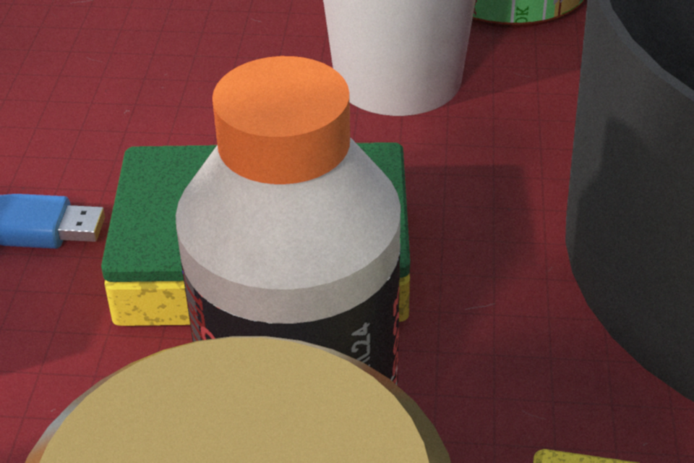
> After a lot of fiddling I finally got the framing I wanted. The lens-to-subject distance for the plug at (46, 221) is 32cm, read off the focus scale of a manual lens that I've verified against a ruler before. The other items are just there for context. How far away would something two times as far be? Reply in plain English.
It works out to 64cm.
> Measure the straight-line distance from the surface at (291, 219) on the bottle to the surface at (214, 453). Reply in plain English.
Straight line: 7.8cm.
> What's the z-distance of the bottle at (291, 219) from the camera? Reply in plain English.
22.2cm from the camera.
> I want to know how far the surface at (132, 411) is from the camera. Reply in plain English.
Depth: 15.4cm.
